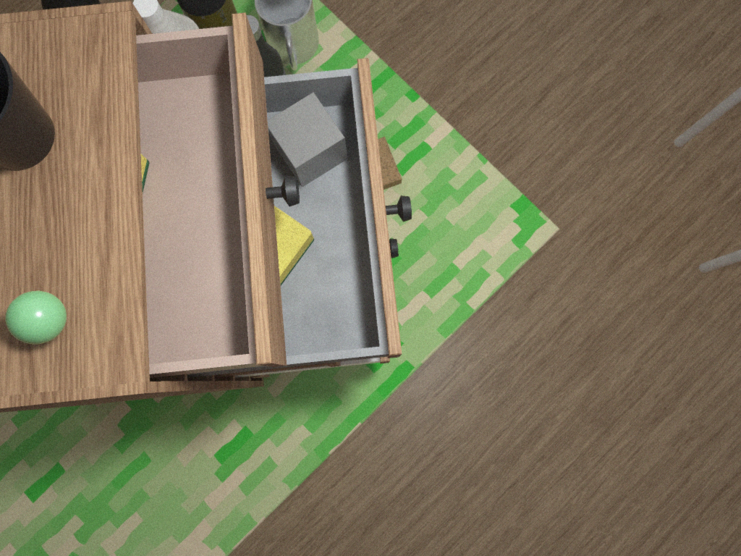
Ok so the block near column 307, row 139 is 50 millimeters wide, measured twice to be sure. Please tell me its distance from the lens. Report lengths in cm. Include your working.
Real size ≈ 5.0 cm (as stated)
Opposite edges: (282, 156), (333, 122)
Size in pixels = √((333 - 282)² + (156 - 122)²) = 61 px
Focal length ≈ 590 px
Depth = focal length × real size / size in pixels = 590 × 5.0 / 61 = 48.4 cm
